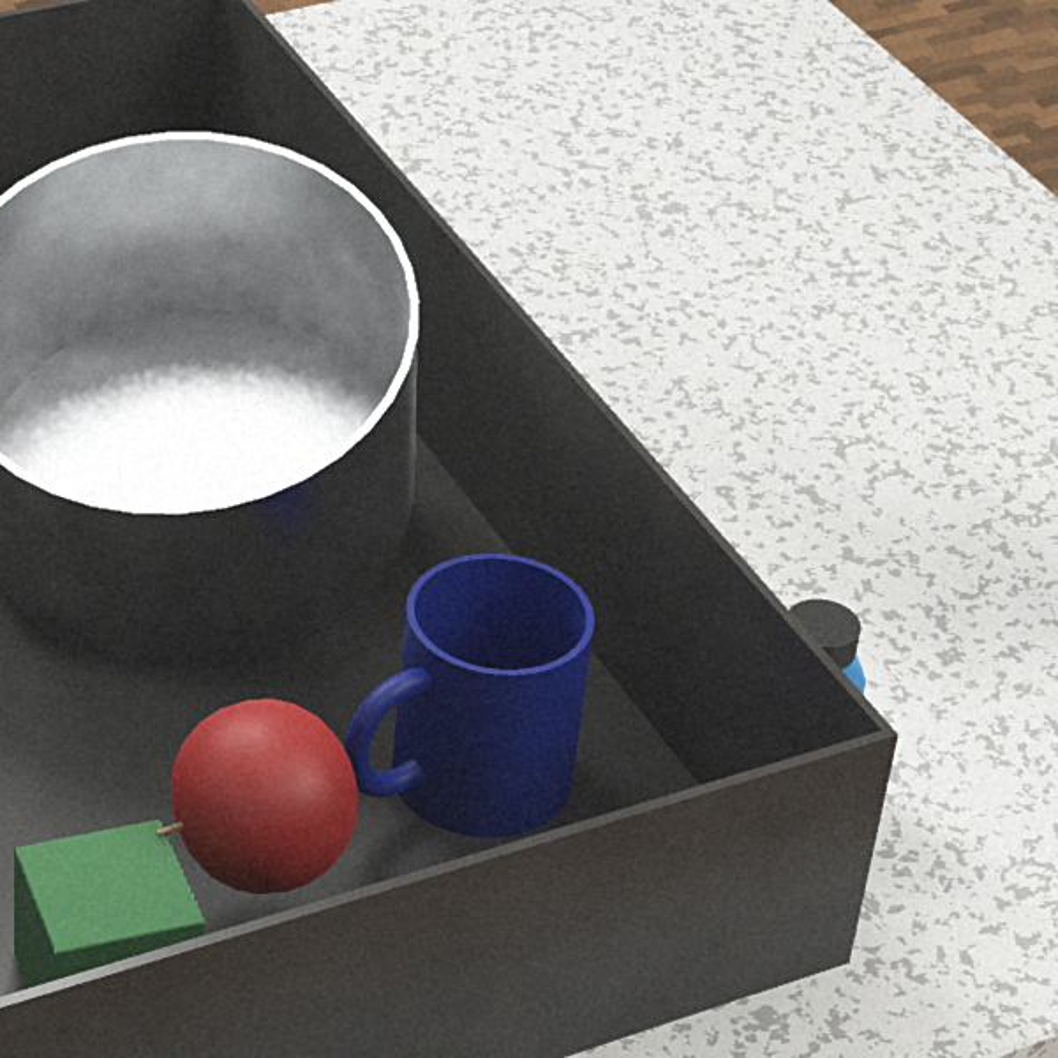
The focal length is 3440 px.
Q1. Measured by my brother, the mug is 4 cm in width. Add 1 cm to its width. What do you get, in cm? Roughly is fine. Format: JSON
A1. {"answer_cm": 5}

